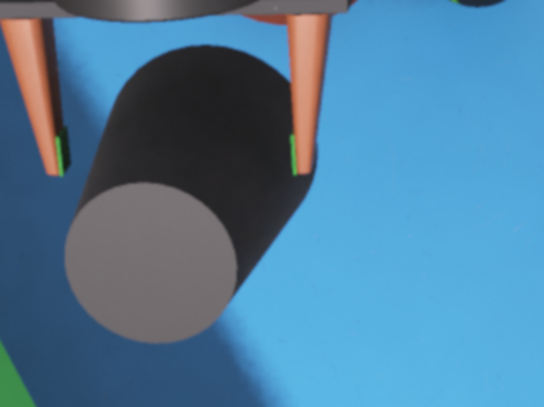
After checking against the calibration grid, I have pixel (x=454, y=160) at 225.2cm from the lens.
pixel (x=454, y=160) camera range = 225.2cm
